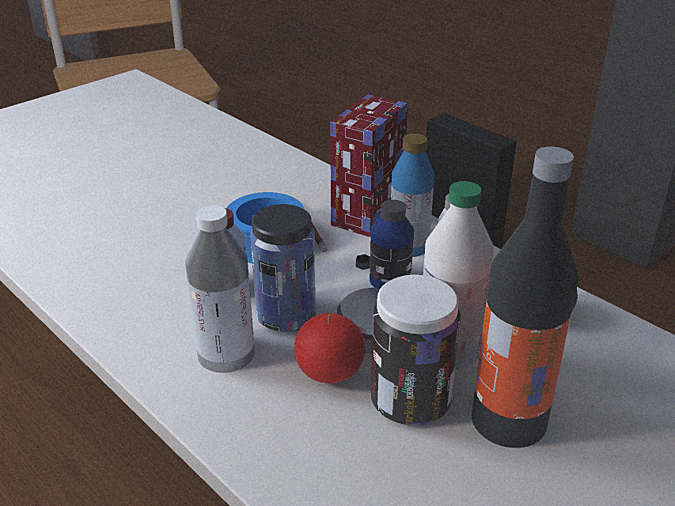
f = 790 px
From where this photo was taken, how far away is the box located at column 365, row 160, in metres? 1.023m
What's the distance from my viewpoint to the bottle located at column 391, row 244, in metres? 0.941m
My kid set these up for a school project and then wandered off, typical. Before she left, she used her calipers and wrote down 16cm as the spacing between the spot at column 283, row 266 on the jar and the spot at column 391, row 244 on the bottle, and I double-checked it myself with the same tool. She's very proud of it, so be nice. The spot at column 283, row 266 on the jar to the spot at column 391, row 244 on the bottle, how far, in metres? 0.16m
